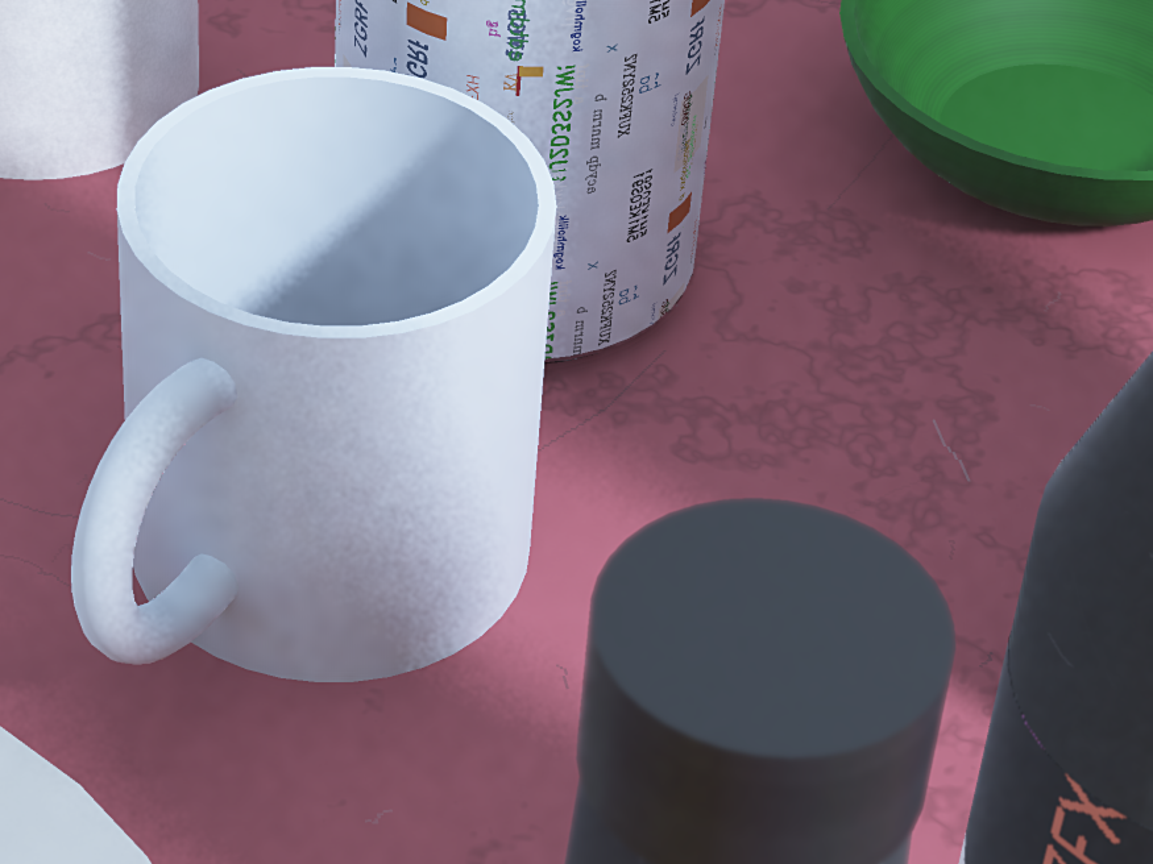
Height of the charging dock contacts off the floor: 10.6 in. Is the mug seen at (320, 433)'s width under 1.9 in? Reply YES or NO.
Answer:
NO.
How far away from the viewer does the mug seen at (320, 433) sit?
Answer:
21.3 in.
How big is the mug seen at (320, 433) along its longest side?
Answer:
4.3 in.
